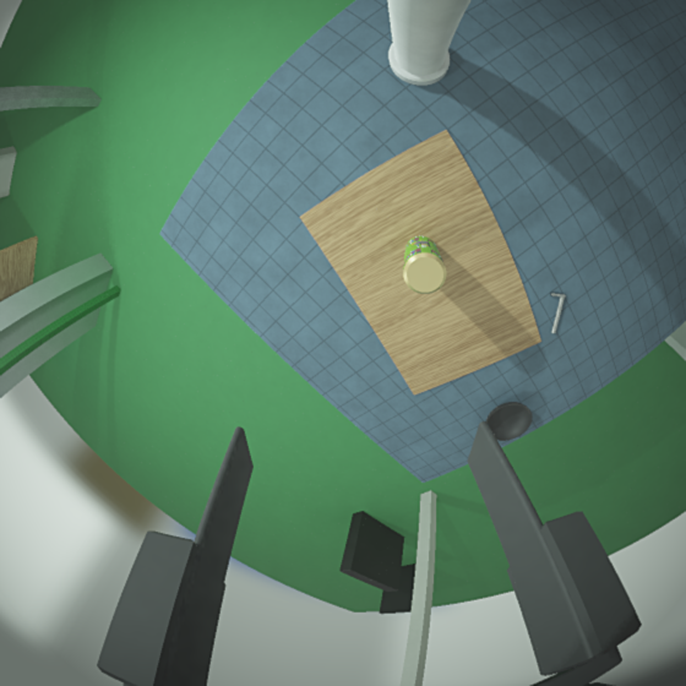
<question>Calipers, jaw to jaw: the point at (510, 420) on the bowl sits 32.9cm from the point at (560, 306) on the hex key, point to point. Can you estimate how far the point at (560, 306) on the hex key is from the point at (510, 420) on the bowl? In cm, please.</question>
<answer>32.9cm.</answer>
